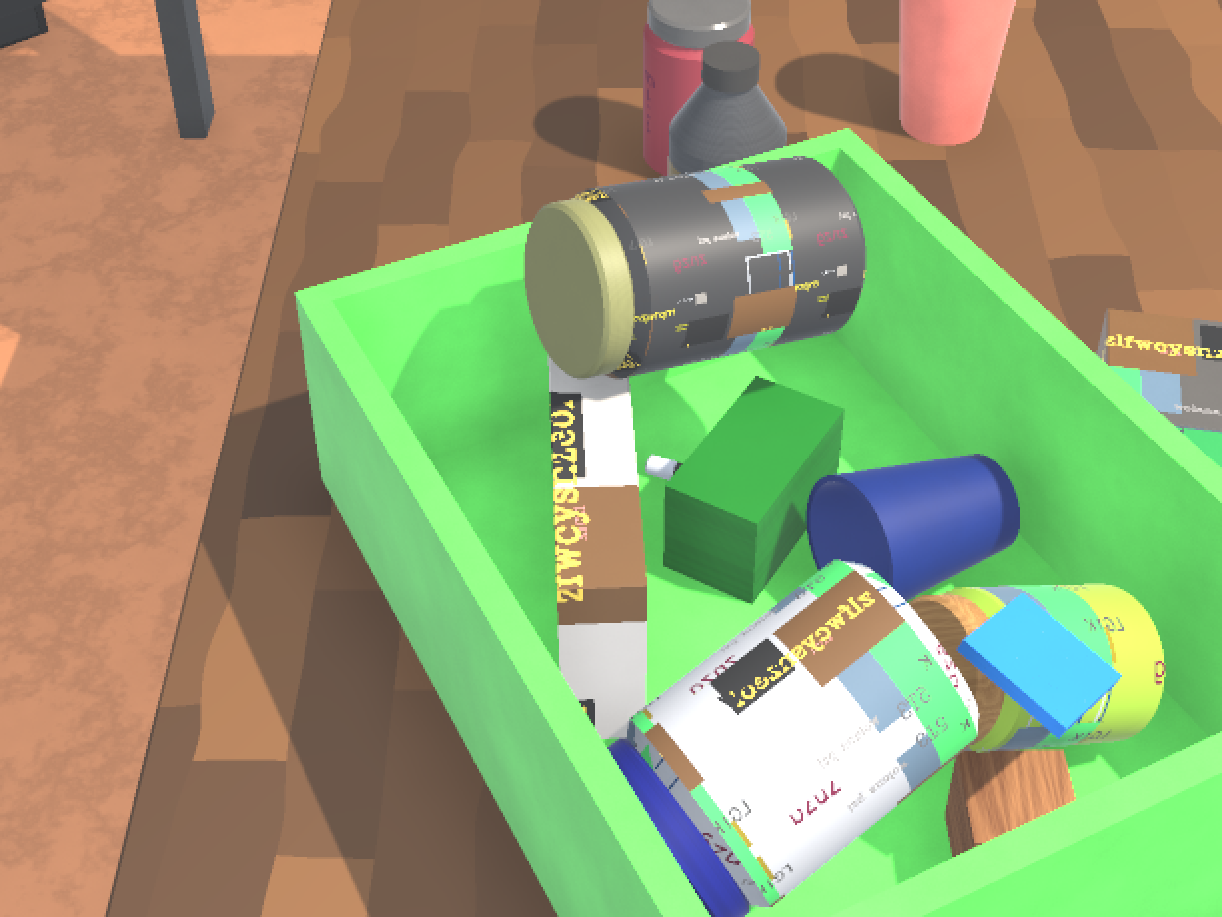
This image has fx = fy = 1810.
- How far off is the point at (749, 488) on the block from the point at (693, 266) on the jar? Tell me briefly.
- Straight line: 11.4 cm.
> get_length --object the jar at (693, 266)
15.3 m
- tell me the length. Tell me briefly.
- Roughly 15.3 cm. The 15.3 m figure must have the wrong number or unit.
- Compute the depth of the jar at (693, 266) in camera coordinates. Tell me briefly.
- Close to 77.4 cm.
